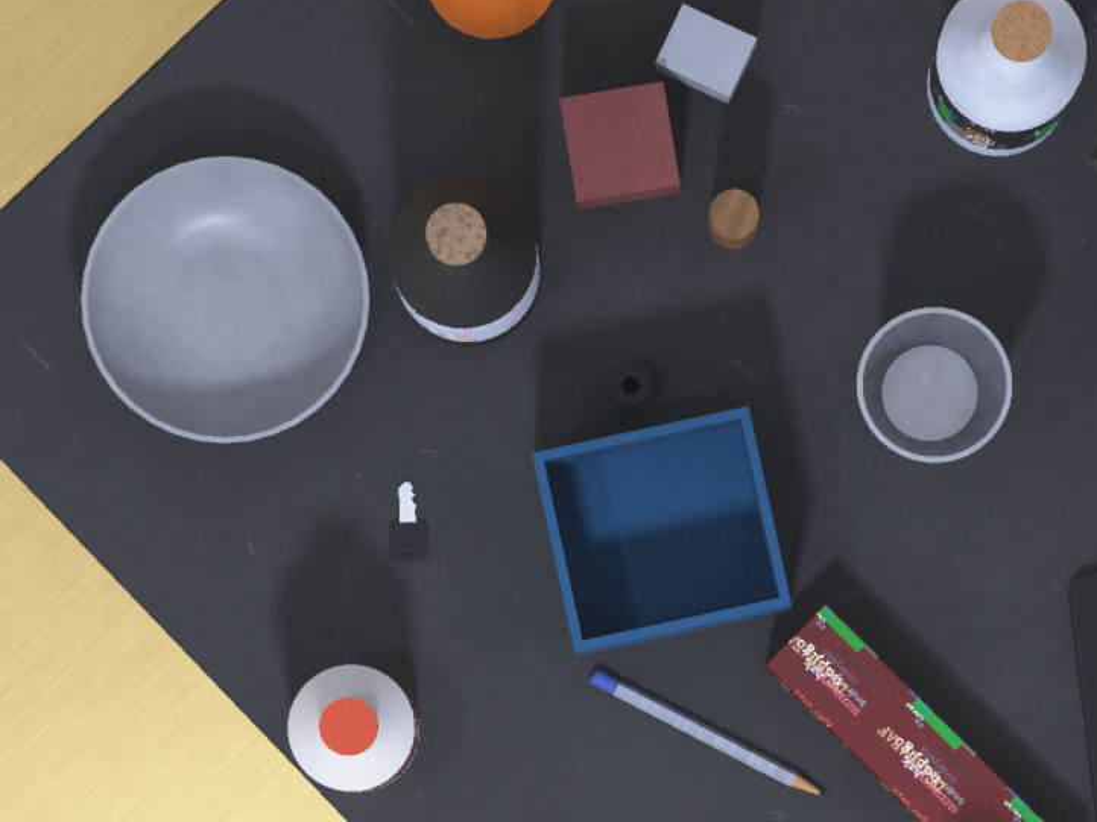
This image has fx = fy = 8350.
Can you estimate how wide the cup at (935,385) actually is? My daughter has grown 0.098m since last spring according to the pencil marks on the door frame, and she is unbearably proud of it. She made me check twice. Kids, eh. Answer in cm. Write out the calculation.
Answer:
Depth ≈ 440.2 cm
Edge pixels: (857, 384), (1011, 384)
Apparent size = 1011 - 857 = 154 px
Physical size = depth × apparent size / focal length = 440.2 × 154 / 8350 = 8.1 cm
